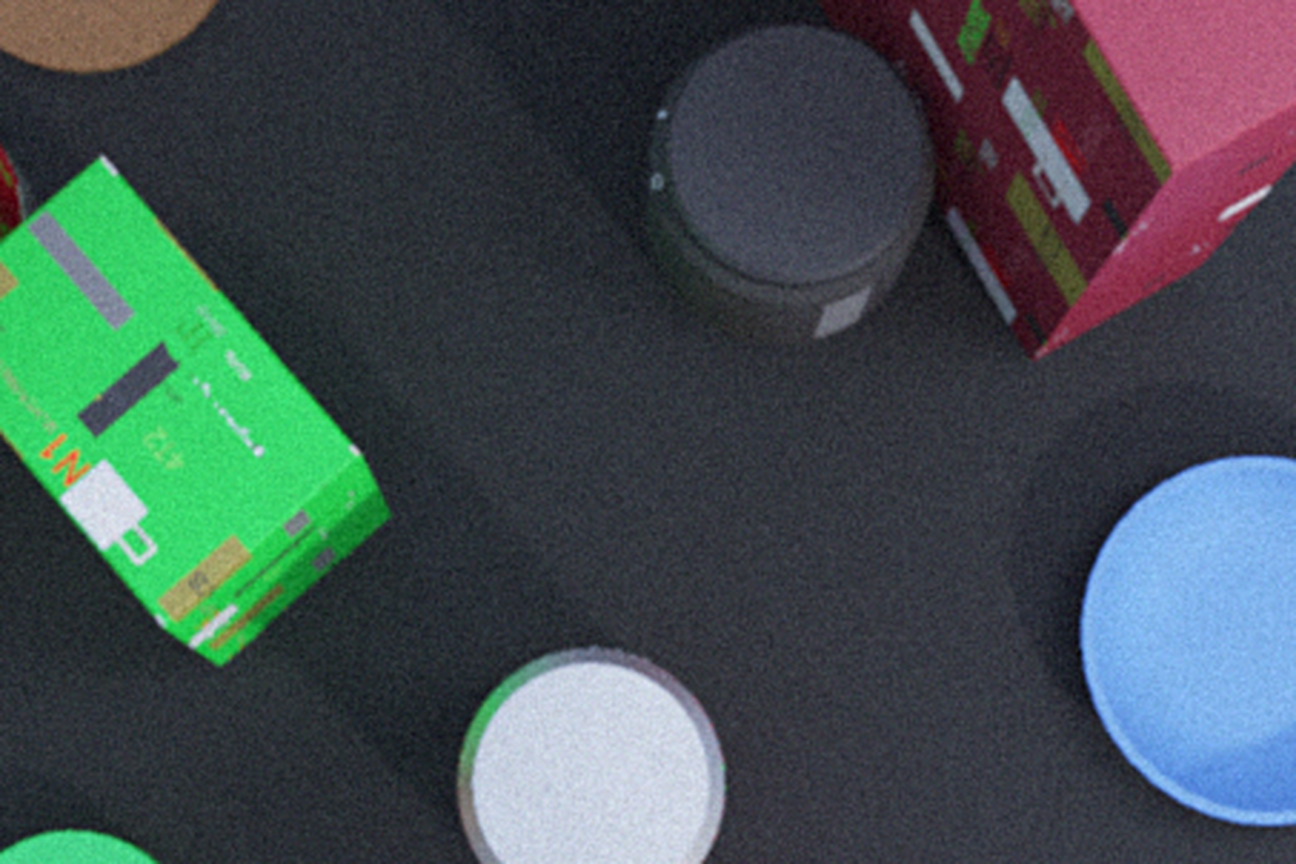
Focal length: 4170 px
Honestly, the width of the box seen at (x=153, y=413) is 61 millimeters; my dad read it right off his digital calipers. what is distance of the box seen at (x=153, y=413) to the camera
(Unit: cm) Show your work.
Physical size ~ 6.1 cm (your figure)
Edge pixels: (57, 498), (251, 332)
Apparent size = sqrt((251 - 57)**2 + (498 - 332)**2) = 255 px
Depth = focal length * physical size / apparent size = 4170 * 6.1 / 255 = 99.8 cm
